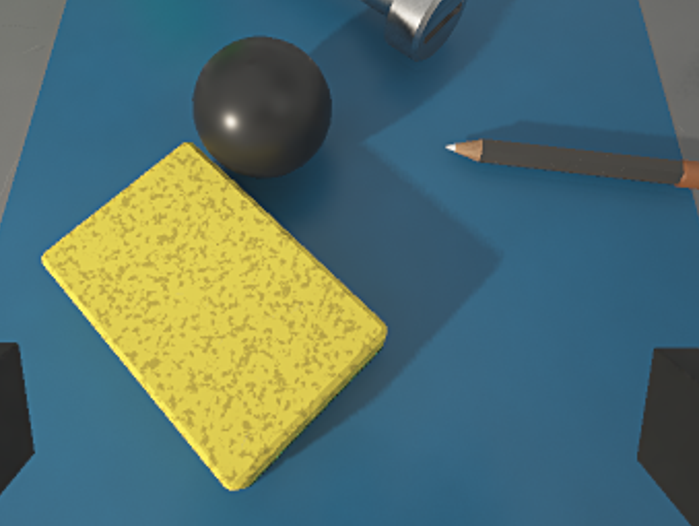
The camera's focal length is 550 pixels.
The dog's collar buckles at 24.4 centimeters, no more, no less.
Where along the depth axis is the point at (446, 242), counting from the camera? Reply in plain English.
Roughly 21.2 centimeters.

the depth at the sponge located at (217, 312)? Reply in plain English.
Roughly 17.7 centimeters.

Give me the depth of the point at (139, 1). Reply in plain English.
Somewhere near 25.6 centimeters.

